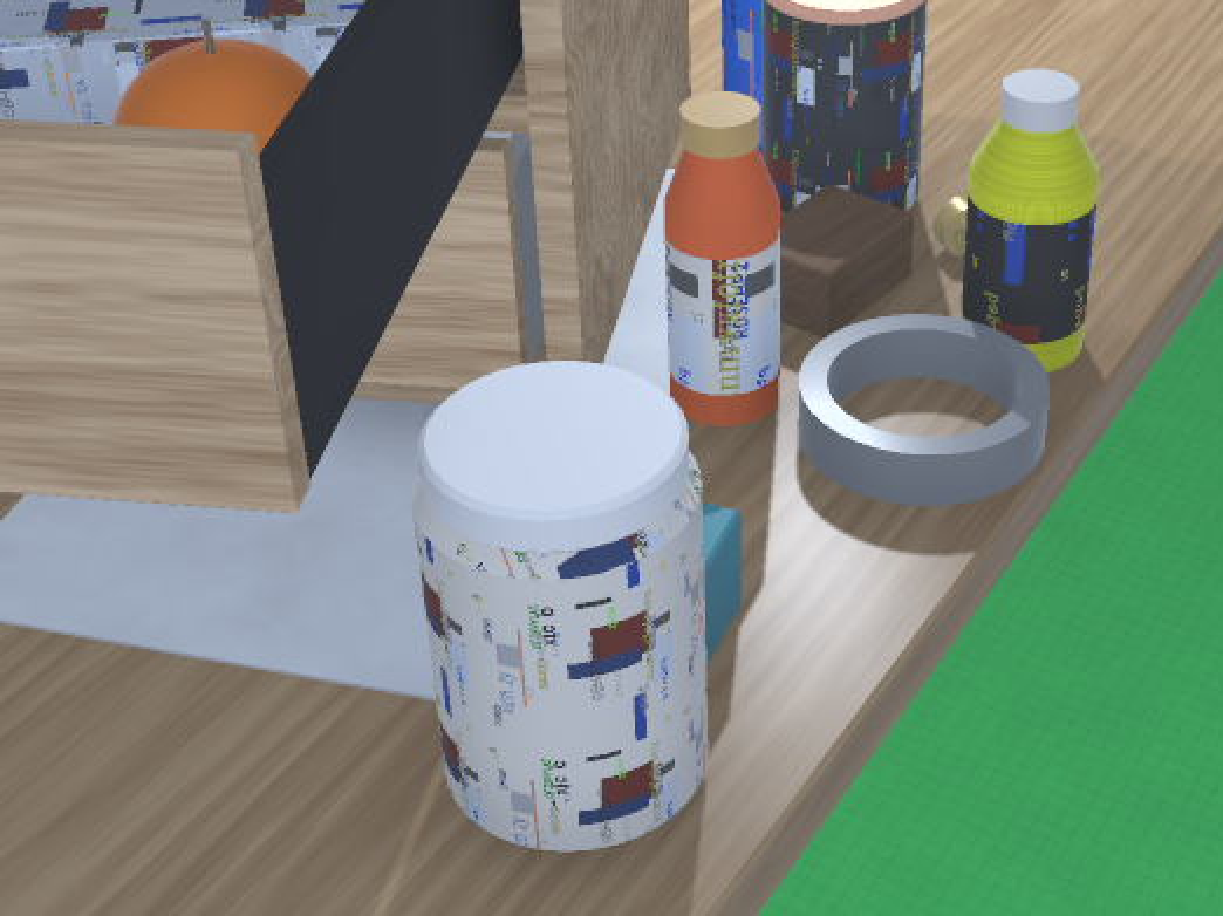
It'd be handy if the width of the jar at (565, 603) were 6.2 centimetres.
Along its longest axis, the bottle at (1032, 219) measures 11 centimetres.
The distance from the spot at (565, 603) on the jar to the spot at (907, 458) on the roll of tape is 22.7 centimetres.
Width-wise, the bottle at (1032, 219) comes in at 4.9 centimetres.
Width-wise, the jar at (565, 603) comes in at 8.1 centimetres.
